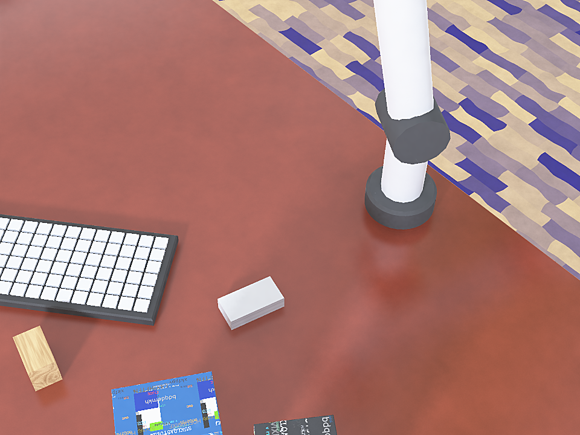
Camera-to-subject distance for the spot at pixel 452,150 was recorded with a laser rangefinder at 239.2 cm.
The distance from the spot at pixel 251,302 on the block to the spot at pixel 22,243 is 29.3 cm.
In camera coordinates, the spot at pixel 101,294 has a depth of 102 cm.
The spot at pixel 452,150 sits 239.2 cm from the camera.
